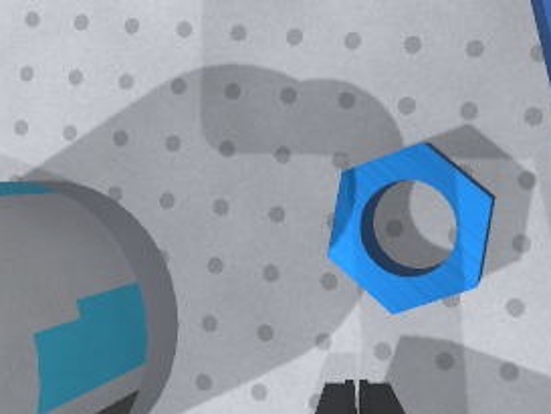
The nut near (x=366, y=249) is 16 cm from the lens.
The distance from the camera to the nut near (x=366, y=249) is 16 cm.
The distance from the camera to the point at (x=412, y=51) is 16.9 cm.
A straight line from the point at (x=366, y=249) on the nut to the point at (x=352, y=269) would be 0.4 cm long.
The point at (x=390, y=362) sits 17.3 cm from the camera.
